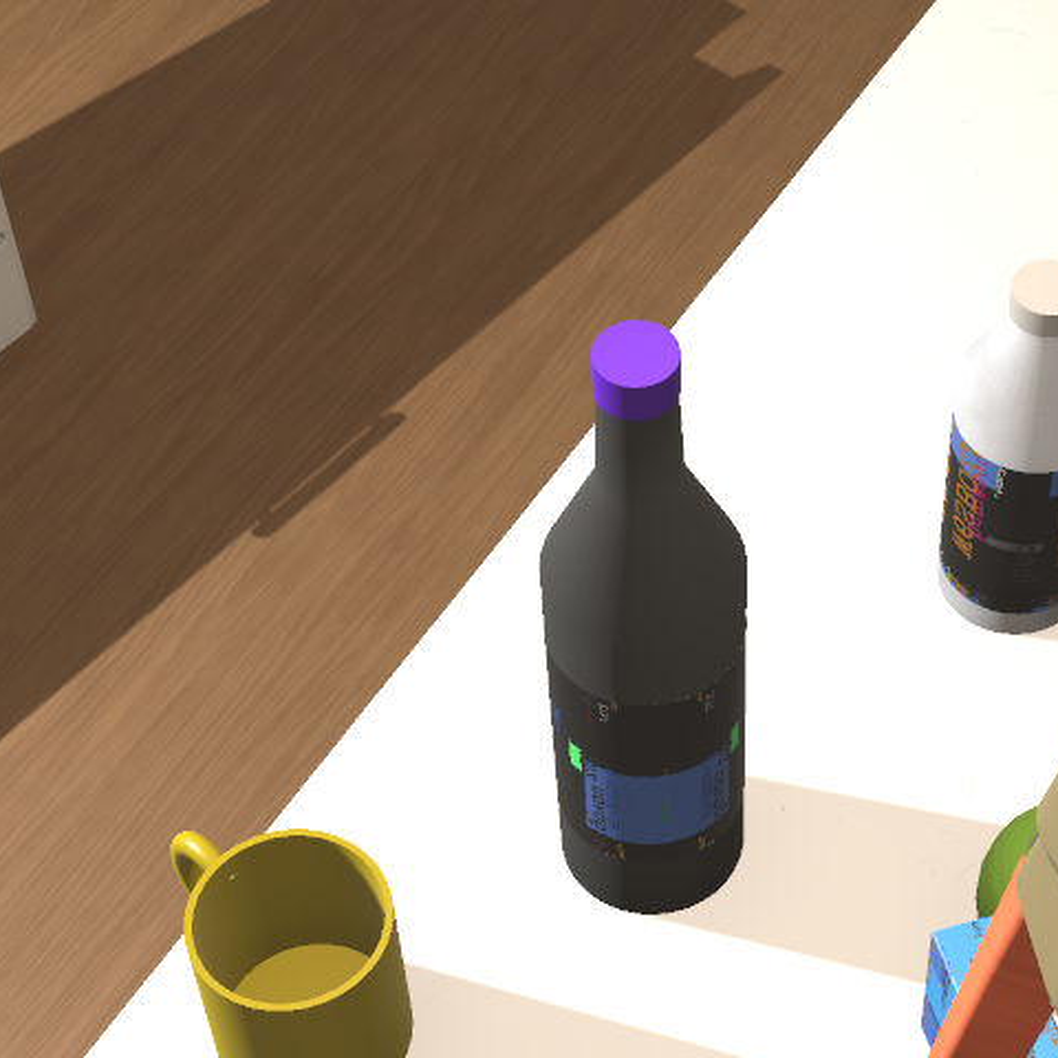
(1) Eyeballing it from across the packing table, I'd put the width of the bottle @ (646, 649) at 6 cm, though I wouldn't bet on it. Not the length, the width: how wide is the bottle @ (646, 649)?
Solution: 7.4 cm.
